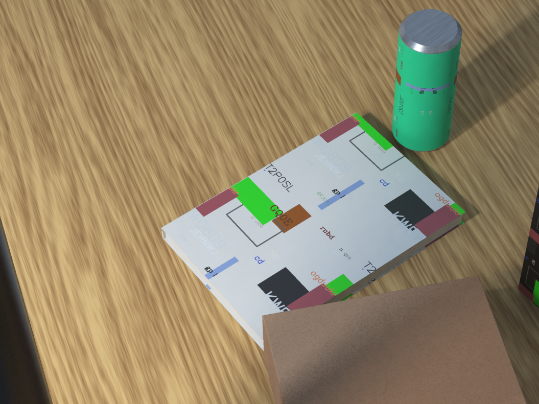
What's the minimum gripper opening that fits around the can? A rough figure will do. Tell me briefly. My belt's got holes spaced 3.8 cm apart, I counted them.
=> About 5 cm.
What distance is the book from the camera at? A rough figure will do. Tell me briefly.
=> 121 cm or so.
